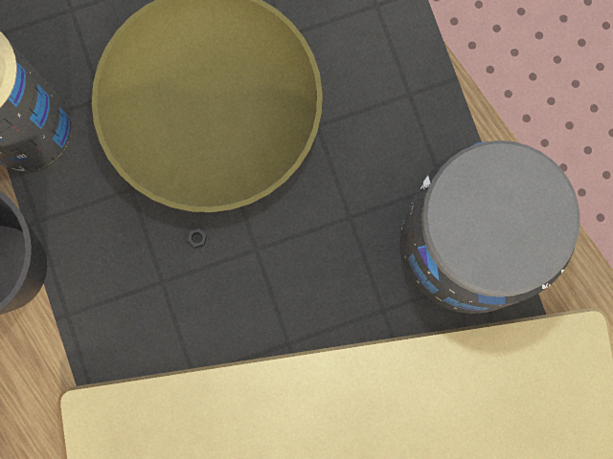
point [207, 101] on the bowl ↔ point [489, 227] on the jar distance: 204 mm
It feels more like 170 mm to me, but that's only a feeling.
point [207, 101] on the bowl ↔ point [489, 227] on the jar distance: 204 mm
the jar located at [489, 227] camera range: 552 mm
